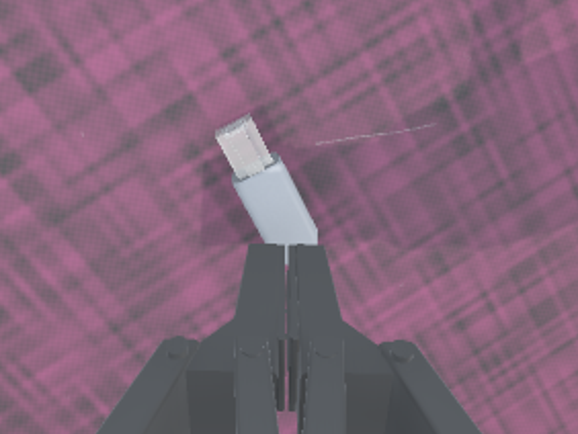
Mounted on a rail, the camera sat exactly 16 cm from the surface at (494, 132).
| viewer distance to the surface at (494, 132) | 16 cm |
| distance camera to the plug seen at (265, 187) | 14.2 cm |
